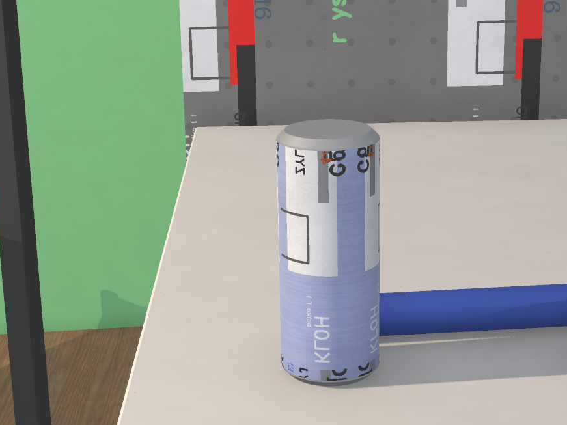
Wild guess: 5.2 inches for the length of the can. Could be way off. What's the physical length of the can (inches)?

5.5 inches

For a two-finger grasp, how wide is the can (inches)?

2.1 inches

